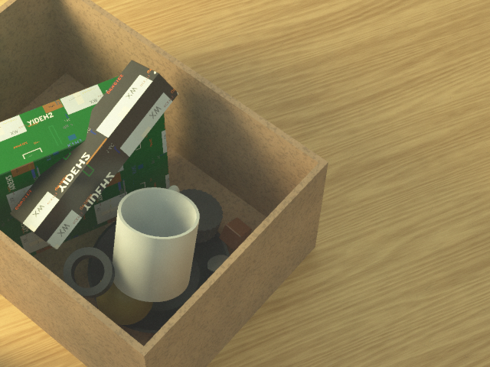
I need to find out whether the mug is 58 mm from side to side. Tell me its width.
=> About 75 mm.
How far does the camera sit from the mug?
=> About 1001 mm.
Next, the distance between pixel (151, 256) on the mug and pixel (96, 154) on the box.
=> About 110 mm.
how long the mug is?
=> About 111 mm.
